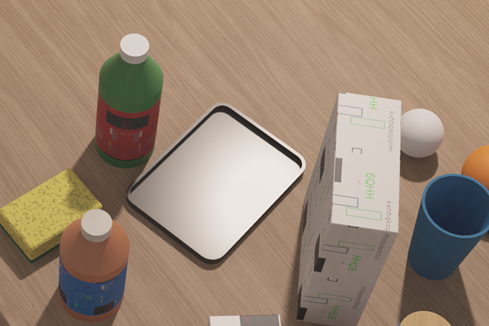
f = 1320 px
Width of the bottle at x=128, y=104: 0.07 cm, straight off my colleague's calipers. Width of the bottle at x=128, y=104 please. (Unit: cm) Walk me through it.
0.07 cm can't be right, so I'll go by the picture.
Distance ~ 142.5 cm
Opposite edges: (97, 97), (160, 104)
Span in pixels = sqrt((160 - 97)**2 + (104 - 97)**2) = 63 px
Real span = distance * span in pixels / focal length = 142.5 * 63 / 1320 = 6.8 cm
